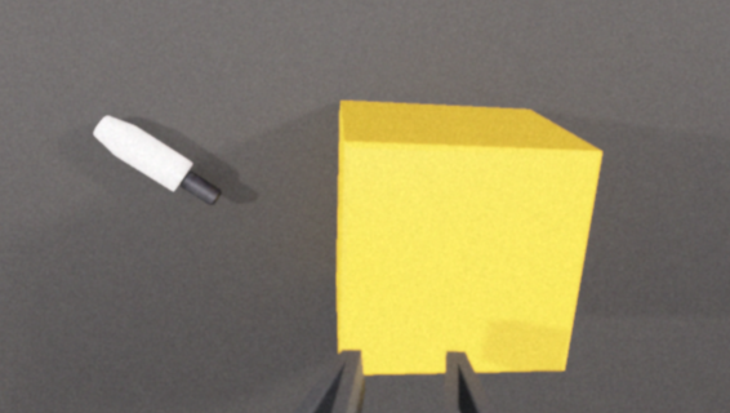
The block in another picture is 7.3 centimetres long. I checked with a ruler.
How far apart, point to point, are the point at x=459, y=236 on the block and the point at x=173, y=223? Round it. About 9 centimetres.
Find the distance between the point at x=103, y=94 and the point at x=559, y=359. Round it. Approximately 14 centimetres.
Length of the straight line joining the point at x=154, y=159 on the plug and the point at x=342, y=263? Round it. Roughly 7 centimetres in a straight line.
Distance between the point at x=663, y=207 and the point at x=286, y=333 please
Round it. About 13 centimetres.
